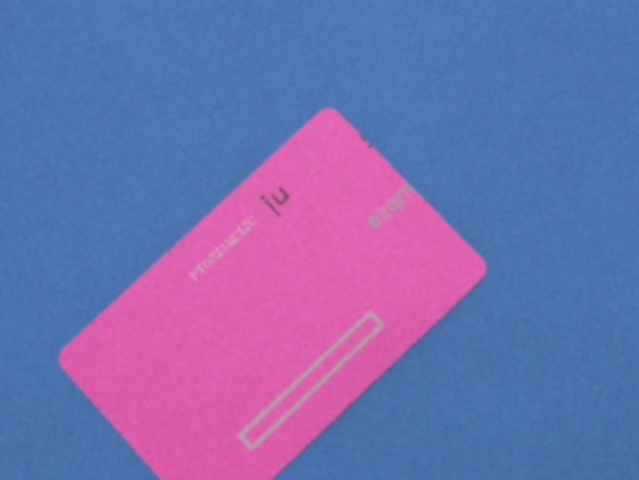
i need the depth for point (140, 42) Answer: It's 0.268 metres away.
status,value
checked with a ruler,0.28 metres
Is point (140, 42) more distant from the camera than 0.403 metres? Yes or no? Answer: no
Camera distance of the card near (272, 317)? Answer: The depth is 0.265 metres.
